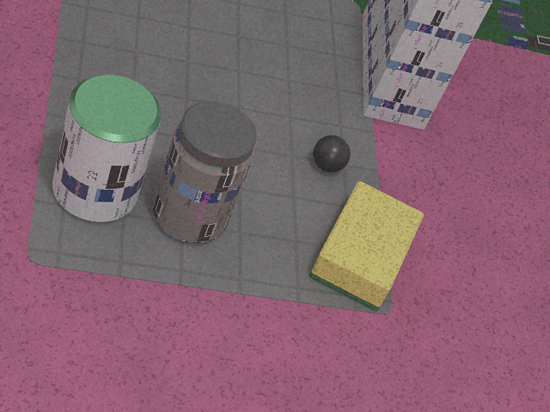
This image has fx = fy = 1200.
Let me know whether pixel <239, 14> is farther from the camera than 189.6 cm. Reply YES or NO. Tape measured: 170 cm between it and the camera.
NO.

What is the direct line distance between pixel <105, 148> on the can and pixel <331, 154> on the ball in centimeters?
33.7 cm.

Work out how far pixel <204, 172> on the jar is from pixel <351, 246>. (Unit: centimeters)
21.4 cm.

